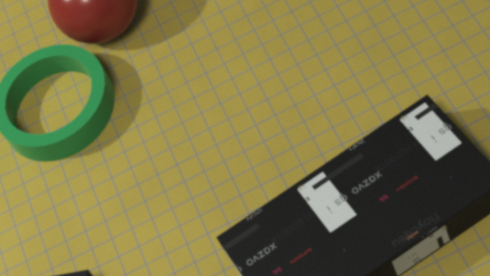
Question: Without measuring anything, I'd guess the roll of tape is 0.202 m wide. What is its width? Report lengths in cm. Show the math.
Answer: Depth ≈ 105.7 cm
Edges: (6, 139), (102, 66)
Apparent size = √((102 − 6)² + (139 − 66)²) = 121 px
Focal length ≈ 1300 px
Real size = depth × apparent size ÷ focal length = 105.7 × 121 ÷ 1300 = 9.8 cm
